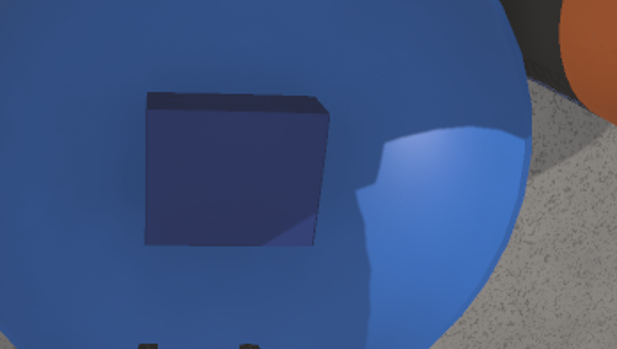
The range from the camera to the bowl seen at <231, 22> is 0.22 m.
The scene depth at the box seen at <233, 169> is 0.21 m.
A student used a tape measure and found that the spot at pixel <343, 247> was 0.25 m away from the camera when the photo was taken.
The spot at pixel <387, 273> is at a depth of 0.24 m.
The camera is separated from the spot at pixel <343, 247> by 0.25 m.
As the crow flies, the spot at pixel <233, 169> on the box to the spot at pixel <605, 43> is 0.13 m.
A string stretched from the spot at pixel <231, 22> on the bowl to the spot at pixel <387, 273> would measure 0.11 m.
